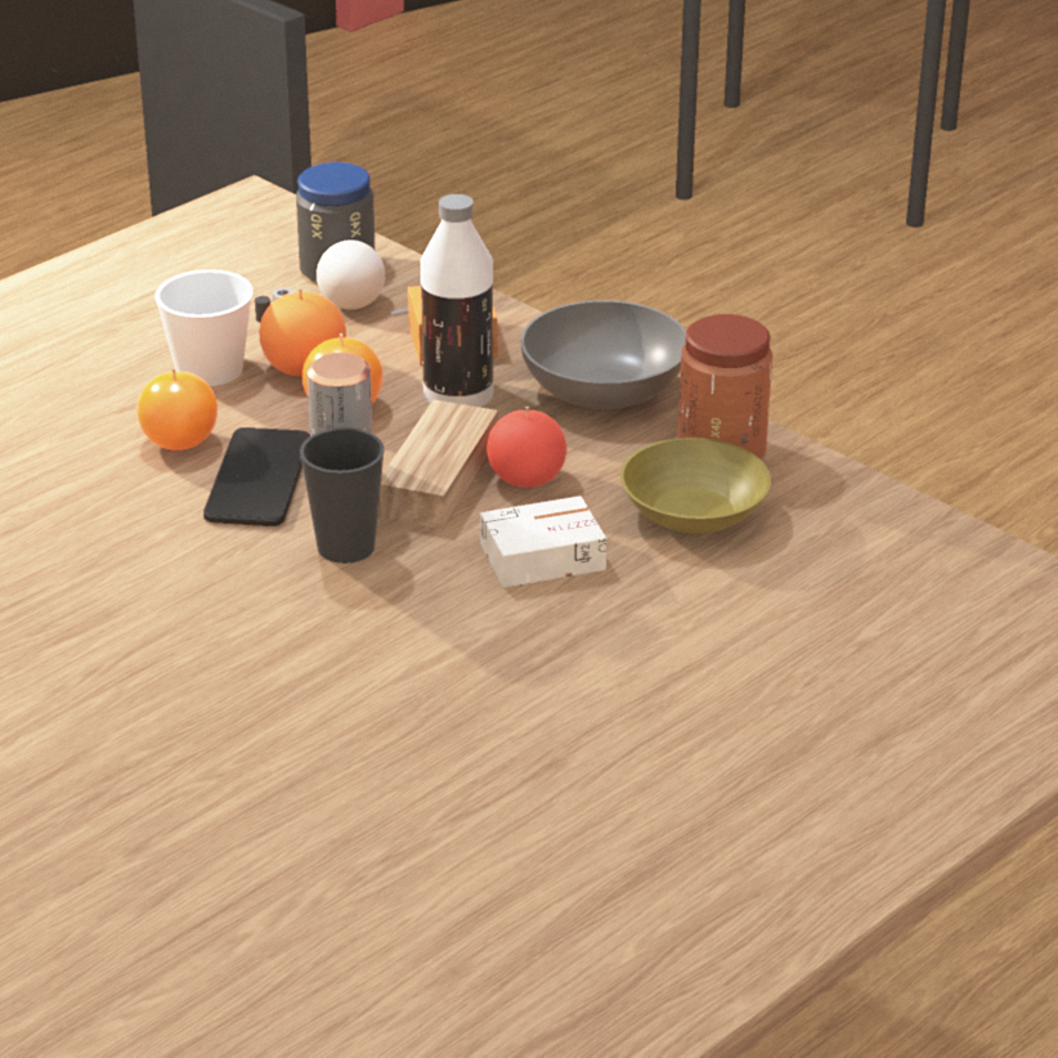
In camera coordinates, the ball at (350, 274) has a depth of 2.38 m.
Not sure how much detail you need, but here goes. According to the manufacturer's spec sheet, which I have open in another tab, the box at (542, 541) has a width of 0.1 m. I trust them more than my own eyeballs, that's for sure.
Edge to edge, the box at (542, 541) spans 0.1 m.
